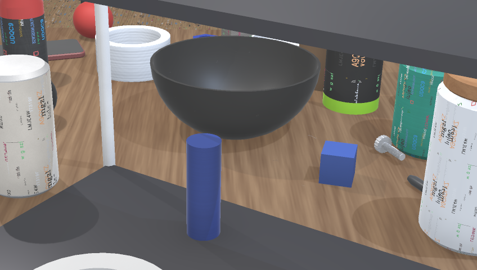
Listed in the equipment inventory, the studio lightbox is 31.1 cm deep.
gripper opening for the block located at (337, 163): 3.4 cm
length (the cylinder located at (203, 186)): 9.1 cm
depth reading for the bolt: 79.5 cm
